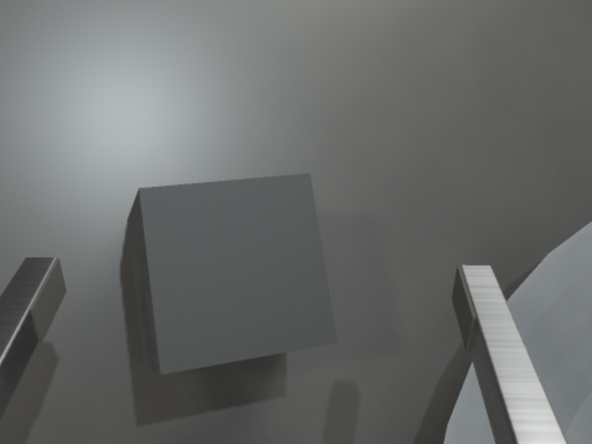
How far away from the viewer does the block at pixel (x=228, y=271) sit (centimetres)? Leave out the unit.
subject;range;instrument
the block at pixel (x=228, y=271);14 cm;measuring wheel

14

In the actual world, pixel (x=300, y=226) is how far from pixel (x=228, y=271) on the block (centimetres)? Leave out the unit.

1.9

